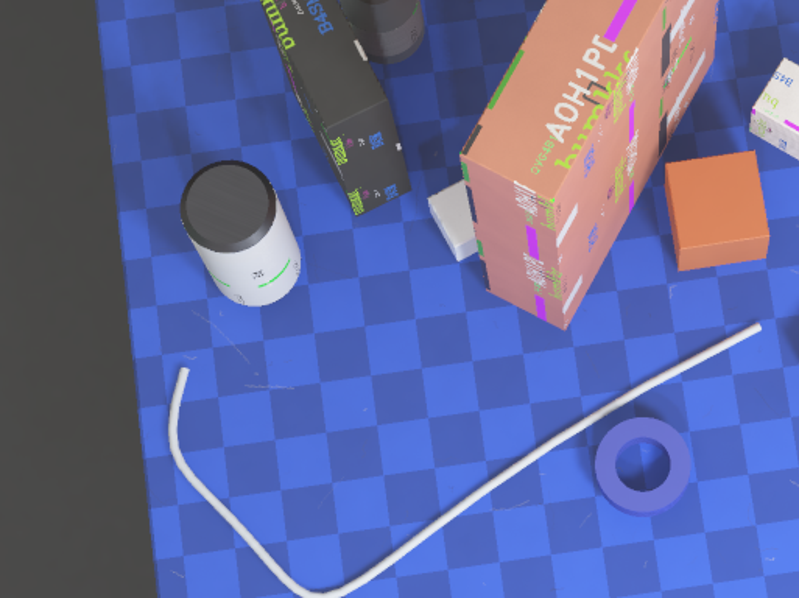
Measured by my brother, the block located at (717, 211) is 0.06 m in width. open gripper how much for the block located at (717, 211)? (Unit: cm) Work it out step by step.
Actual size = 6.0 cm (given)
Answer: 6.0 cm
